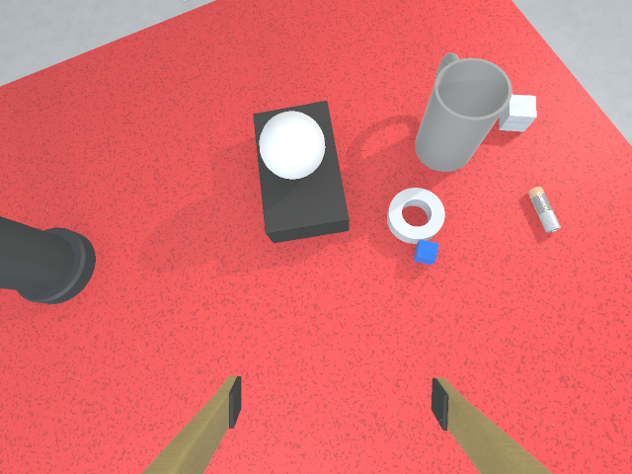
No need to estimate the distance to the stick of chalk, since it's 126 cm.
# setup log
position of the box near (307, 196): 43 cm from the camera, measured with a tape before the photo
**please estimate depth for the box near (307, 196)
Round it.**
43 cm.

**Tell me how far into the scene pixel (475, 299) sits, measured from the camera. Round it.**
42 cm.

